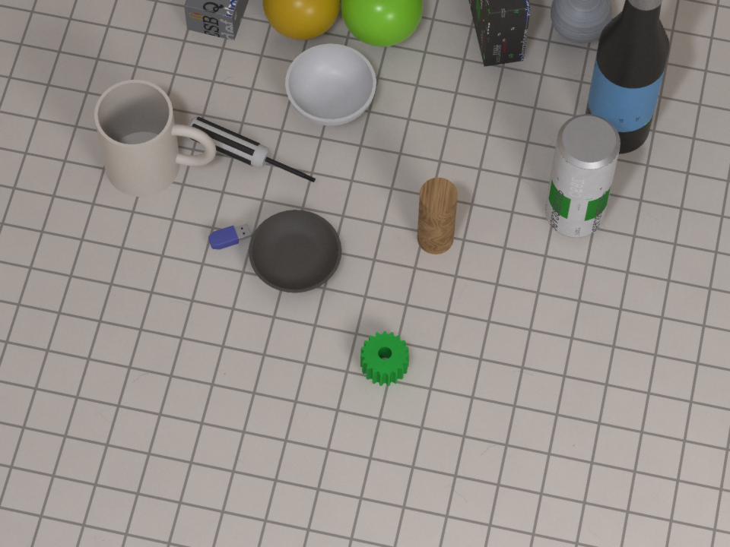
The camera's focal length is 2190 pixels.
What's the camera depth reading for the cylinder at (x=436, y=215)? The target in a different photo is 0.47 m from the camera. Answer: 1.86 m.
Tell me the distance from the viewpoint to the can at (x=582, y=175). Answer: 1.83 m.
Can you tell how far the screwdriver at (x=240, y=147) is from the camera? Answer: 1.95 m.
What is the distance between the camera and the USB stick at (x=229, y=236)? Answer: 1.92 m.
